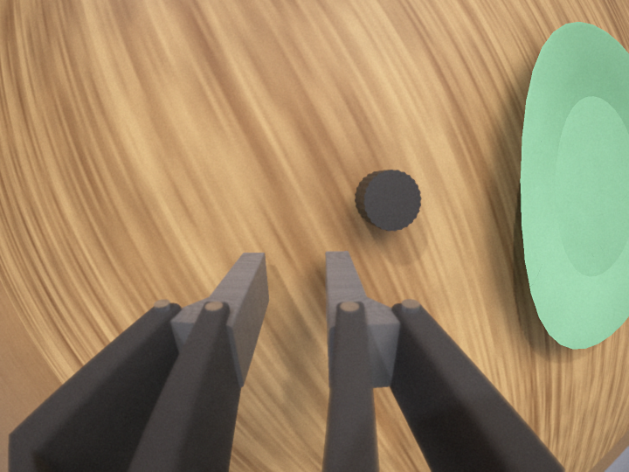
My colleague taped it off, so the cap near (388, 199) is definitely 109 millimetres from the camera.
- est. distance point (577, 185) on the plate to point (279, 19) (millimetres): 180
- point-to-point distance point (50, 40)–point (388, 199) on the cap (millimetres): 184
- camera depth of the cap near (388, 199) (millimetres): 109
